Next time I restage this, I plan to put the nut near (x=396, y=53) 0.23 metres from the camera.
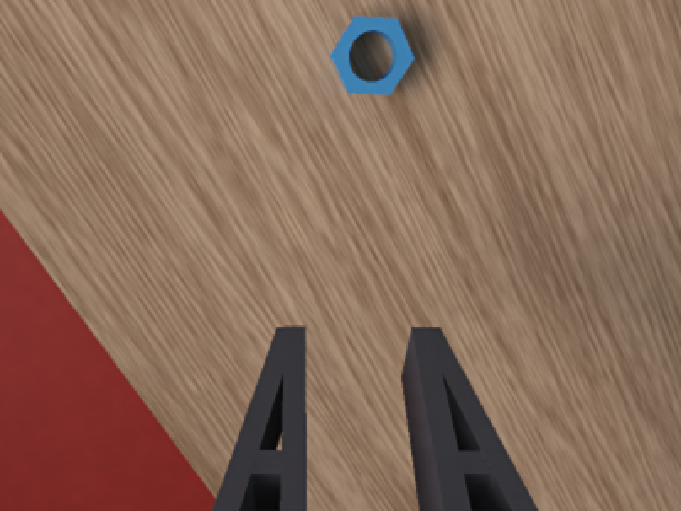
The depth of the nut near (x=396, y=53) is 0.16 metres.
